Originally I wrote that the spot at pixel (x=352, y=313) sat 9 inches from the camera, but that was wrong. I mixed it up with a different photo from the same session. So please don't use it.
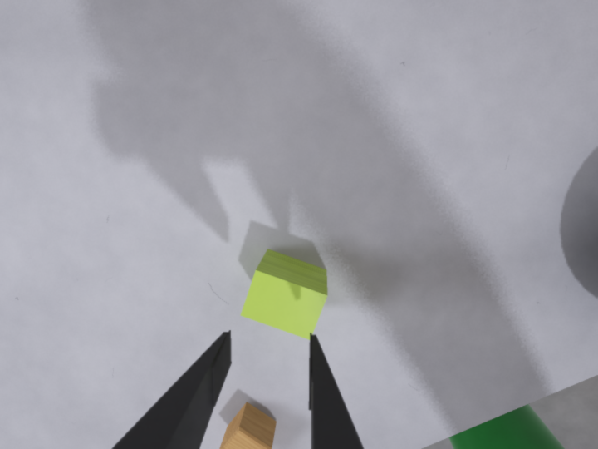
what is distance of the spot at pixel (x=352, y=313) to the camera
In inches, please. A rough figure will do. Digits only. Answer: 10
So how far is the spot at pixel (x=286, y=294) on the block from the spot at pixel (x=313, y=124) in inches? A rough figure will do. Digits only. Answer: 4
